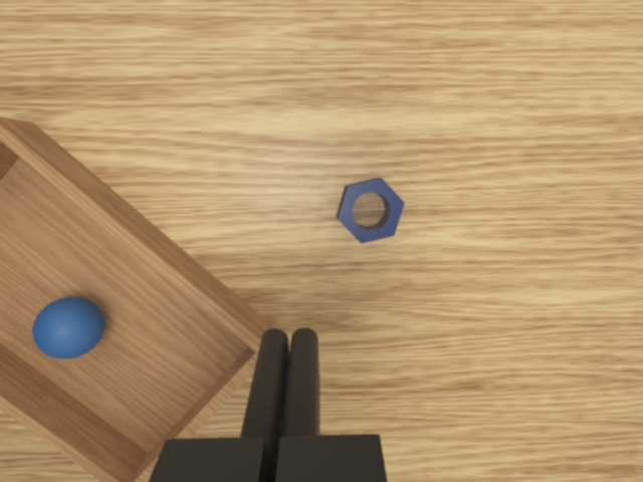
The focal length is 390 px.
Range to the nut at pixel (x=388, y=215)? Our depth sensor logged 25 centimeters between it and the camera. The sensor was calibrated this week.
According to the information above, 25 centimeters.

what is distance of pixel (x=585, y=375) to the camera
The camera is 29.1 centimeters from pixel (x=585, y=375).

